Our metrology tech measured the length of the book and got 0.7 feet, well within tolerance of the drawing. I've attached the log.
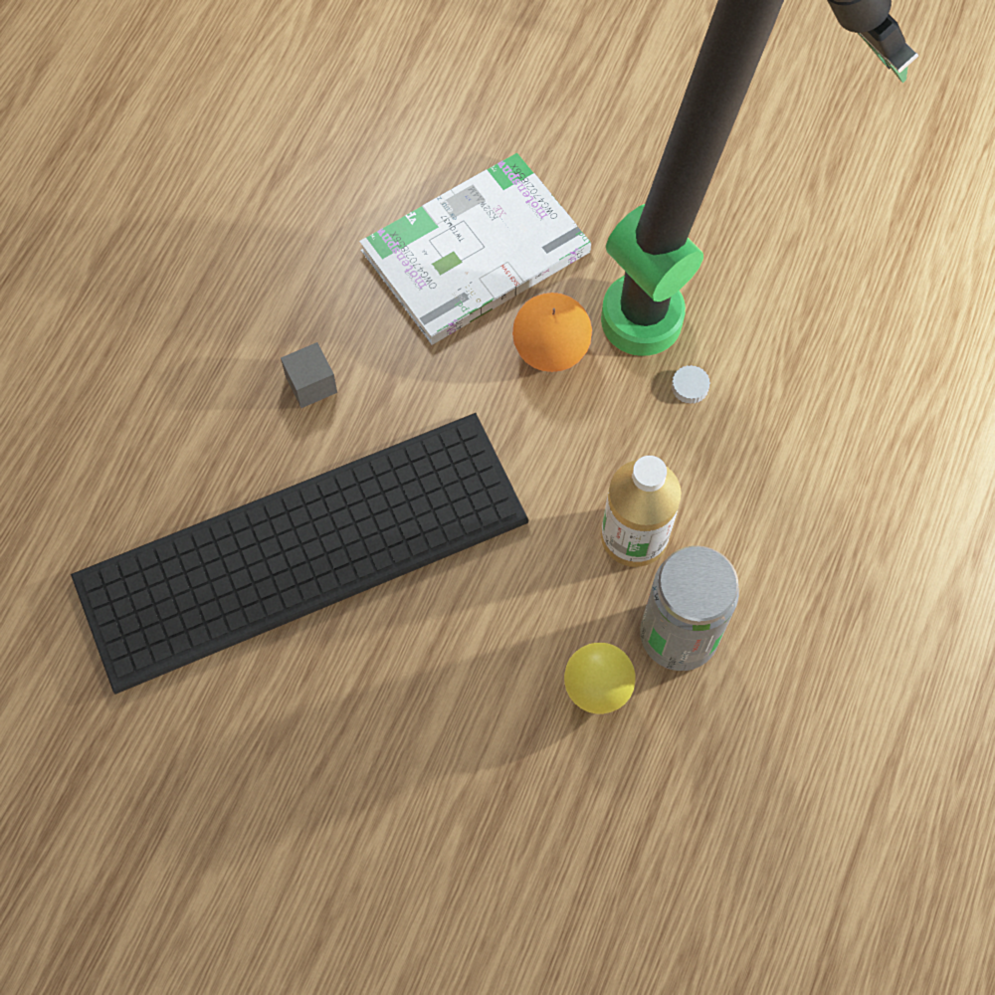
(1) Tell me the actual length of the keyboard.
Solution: 1.5 feet
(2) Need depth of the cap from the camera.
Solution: 5.4 feet
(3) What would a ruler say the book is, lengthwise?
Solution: 0.7 feet
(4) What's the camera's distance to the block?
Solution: 5.2 feet
